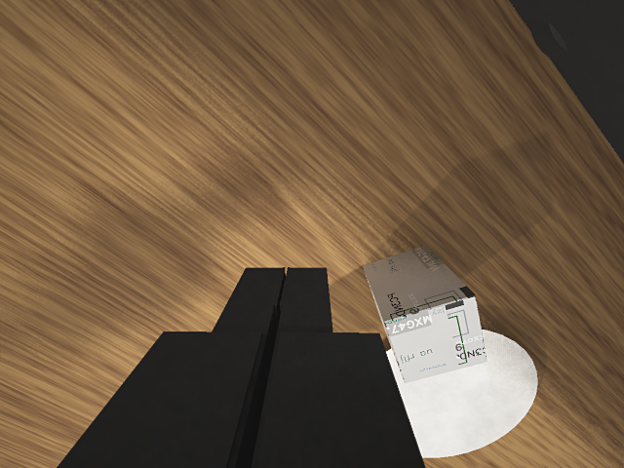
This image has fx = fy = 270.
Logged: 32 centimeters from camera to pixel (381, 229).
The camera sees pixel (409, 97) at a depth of 27 centimeters.
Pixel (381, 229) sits 32 centimeters from the camera.
